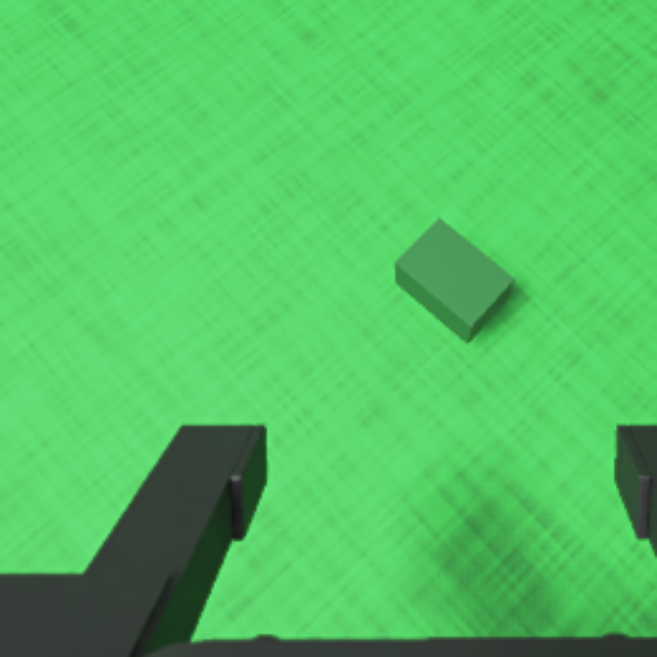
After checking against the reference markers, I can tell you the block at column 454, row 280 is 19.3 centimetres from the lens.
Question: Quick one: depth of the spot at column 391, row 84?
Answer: ~22.4 centimetres

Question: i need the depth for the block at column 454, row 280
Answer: 19.3 centimetres

